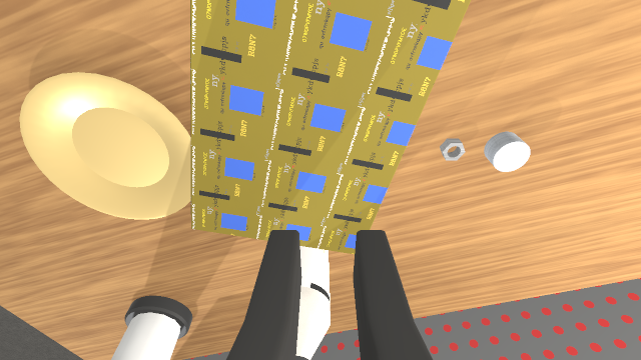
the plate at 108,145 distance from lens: 31 centimeters
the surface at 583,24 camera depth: 25 centimeters
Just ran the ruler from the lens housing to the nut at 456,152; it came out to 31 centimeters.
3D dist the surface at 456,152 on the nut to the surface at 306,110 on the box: 18 centimeters
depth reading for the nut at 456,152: 31 centimeters
